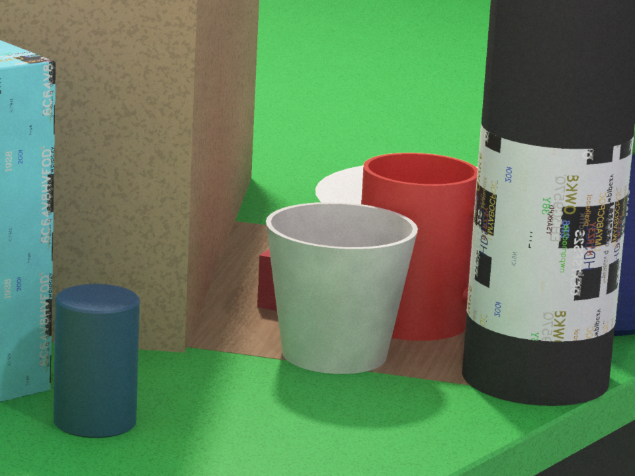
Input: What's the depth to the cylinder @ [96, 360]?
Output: approximately 119.1cm
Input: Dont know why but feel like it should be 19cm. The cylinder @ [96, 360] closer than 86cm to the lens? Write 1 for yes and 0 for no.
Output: 0
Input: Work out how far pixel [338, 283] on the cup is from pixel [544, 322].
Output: approximately 12.2cm
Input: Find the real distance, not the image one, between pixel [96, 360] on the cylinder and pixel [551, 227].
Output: approximately 26.8cm
